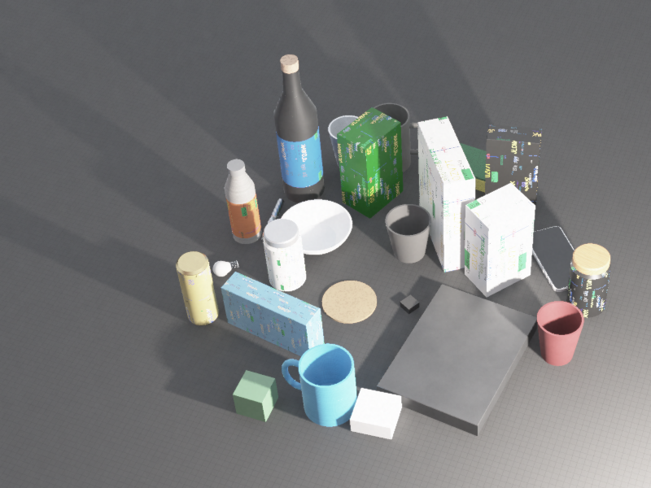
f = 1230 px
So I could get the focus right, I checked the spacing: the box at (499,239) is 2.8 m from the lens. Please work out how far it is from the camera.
2.8 m

